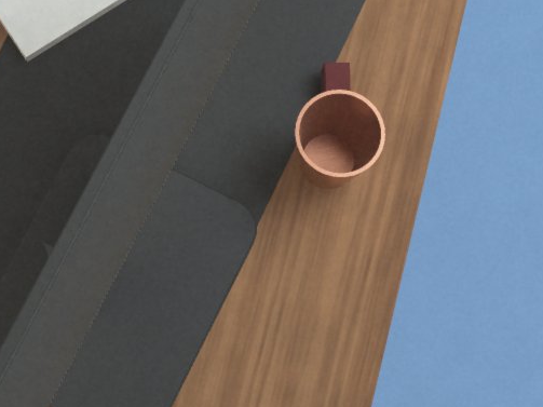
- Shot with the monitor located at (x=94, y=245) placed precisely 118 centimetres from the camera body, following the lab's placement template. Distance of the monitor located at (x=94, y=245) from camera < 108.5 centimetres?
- no
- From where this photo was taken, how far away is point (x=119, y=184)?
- about 114.9 centimetres
